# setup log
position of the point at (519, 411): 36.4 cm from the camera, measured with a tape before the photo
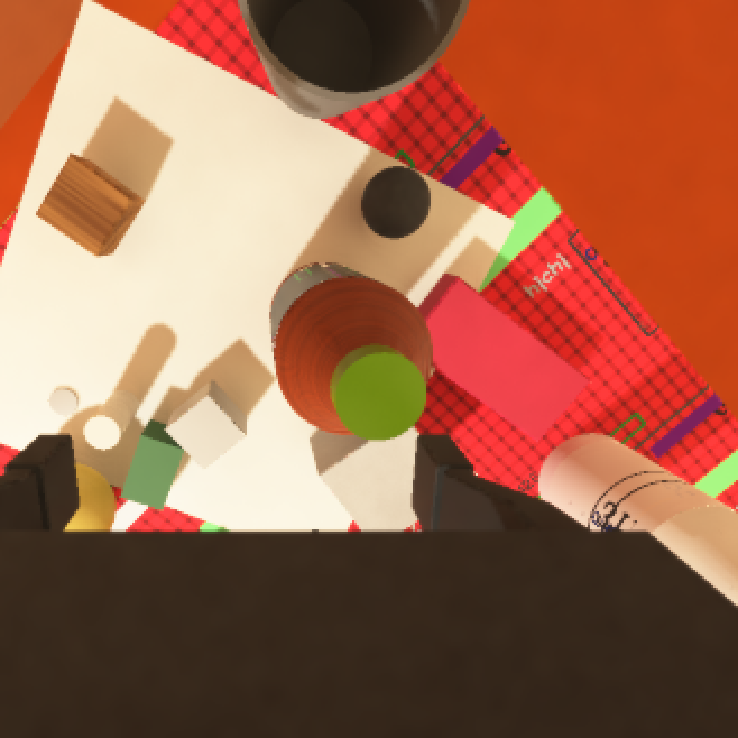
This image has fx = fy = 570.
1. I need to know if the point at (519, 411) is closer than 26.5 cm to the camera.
nope
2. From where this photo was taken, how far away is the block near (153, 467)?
32.4 cm
